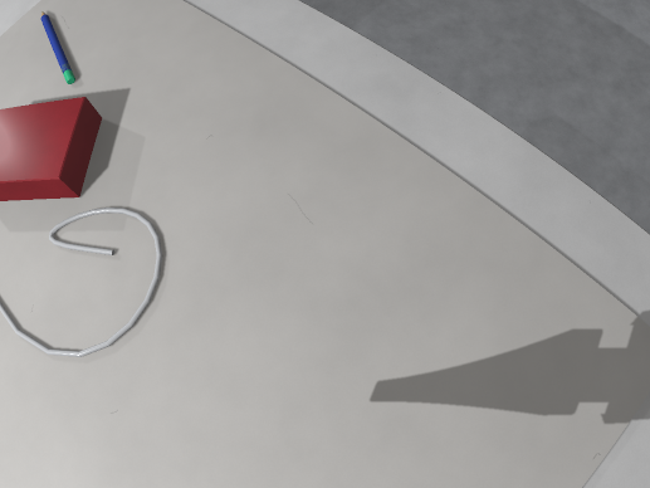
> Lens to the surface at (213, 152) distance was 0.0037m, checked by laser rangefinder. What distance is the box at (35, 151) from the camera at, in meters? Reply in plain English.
Around 0.32m.
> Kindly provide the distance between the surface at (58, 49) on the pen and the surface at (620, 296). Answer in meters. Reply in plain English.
roughly 0.428m
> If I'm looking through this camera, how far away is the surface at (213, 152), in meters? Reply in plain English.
Roughly 0.331m. The 0.0037m figure must have the wrong number or unit.
